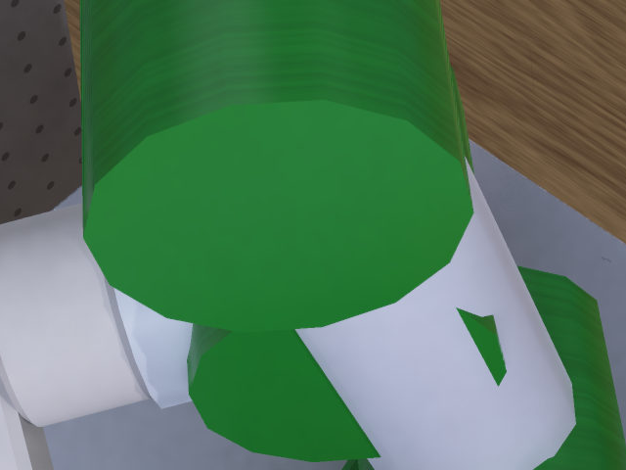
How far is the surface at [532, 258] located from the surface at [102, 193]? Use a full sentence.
In the real scene, the surface at [532, 258] and the surface at [102, 193] are separated by 45 centimetres, point to point.

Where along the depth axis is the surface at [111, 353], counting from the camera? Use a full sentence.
The distance from the camera to the surface at [111, 353] is 63.2 centimetres.

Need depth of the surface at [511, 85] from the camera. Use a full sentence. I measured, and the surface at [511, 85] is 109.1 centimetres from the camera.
The camera is separated from the surface at [511, 85] by 109.1 centimetres.

